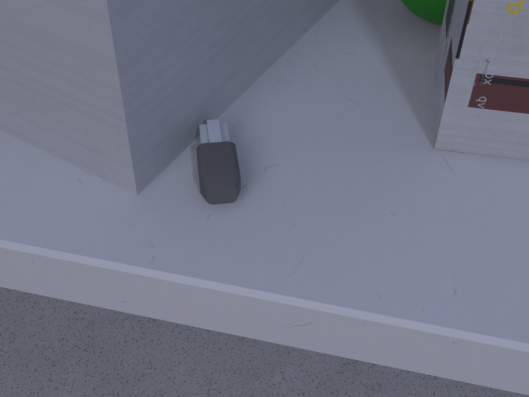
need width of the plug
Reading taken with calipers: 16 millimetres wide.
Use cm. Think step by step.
Physical size = 1.6 cm (from the question)
So the width is 1.6 cm.
